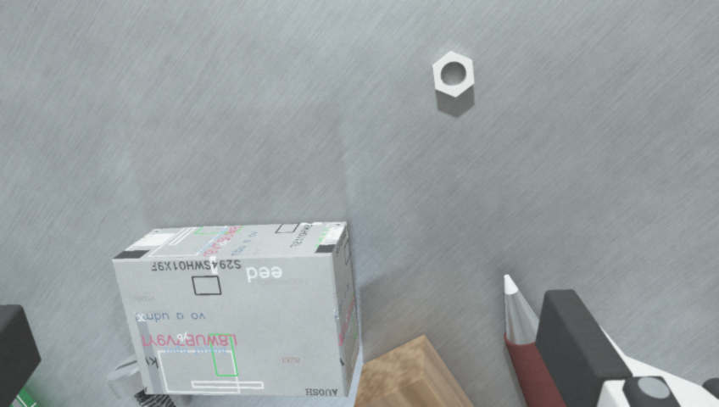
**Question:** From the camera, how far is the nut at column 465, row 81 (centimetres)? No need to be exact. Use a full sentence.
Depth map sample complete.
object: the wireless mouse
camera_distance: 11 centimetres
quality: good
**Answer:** The camera sees the nut at column 465, row 81 at a depth of 17 centimetres.

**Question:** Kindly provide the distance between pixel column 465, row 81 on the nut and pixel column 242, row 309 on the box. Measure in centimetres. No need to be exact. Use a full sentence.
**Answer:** Going straight from pixel column 465, row 81 on the nut to pixel column 242, row 309 on the box covers 11 centimetres.

